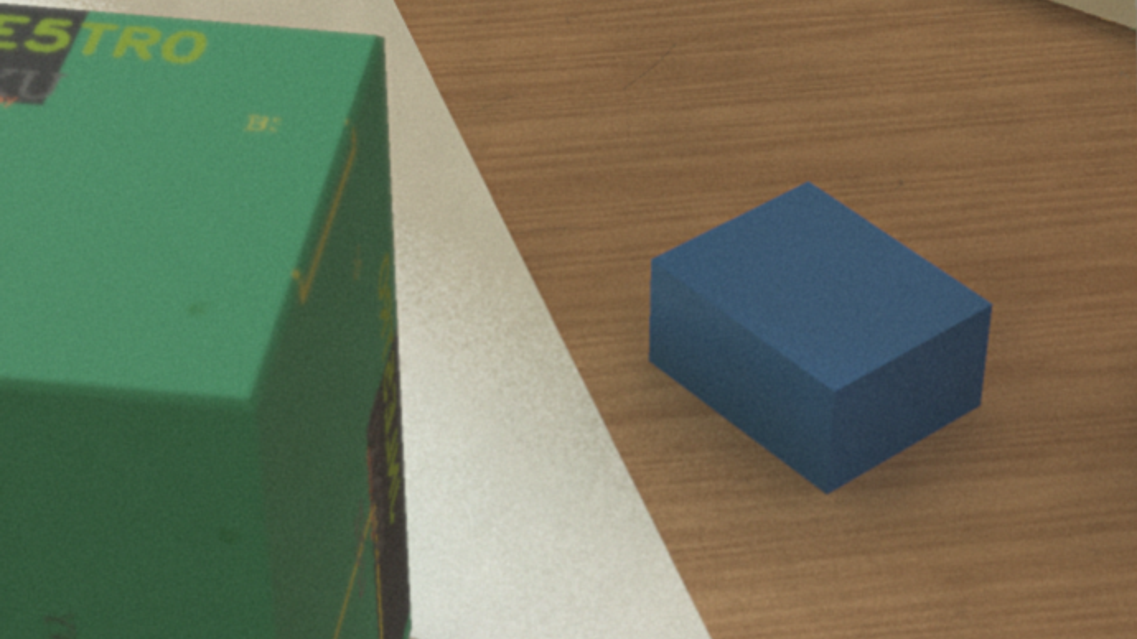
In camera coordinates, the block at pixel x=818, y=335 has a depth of 42.5 centimeters.
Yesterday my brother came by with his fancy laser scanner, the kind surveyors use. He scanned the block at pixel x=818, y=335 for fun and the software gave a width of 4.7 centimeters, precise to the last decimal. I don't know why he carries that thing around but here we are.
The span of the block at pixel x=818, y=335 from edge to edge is 4.7 centimeters.
